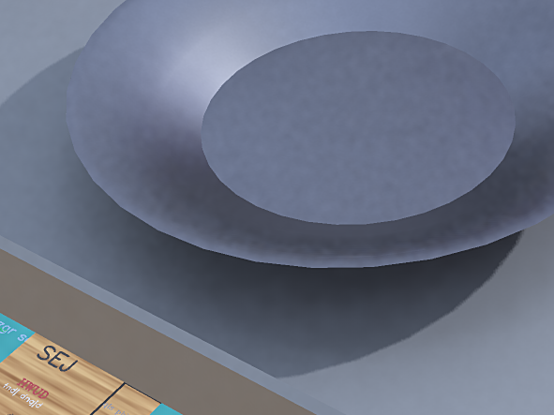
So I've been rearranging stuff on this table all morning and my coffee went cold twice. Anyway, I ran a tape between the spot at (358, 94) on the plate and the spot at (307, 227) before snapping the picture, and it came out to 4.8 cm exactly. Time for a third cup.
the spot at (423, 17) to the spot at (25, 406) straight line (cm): 76.5
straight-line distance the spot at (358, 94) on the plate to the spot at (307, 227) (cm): 4.8
